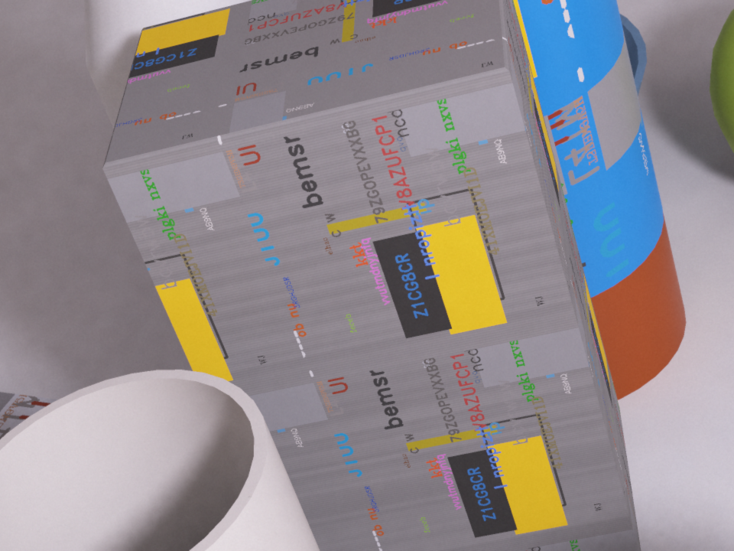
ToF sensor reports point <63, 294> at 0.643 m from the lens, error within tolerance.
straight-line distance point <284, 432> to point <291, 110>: 0.091 m
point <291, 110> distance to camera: 0.372 m
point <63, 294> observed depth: 0.643 m
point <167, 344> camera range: 0.596 m
